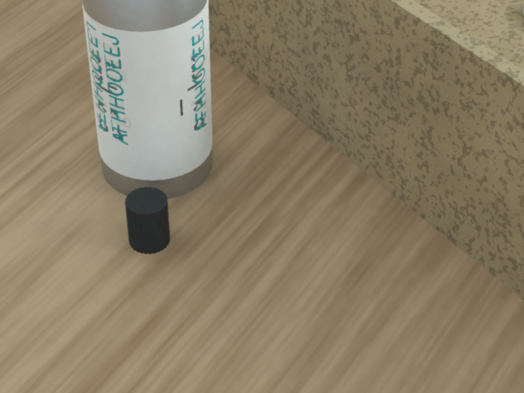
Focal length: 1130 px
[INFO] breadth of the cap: 2.2 cm
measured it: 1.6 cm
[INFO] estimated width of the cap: 1.6 cm
